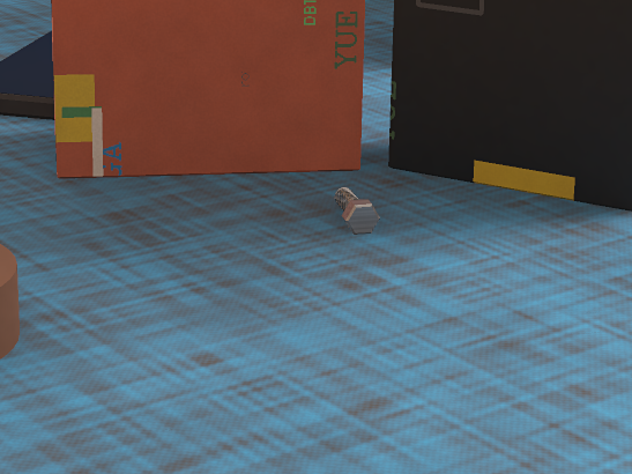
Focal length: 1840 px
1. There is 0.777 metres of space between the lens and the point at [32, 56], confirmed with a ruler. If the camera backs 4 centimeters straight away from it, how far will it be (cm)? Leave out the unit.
81.7
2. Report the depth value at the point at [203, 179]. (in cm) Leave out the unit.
65.5
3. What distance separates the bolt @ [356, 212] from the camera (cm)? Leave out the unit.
60.1
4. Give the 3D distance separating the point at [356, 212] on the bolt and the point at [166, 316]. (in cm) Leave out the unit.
9.1
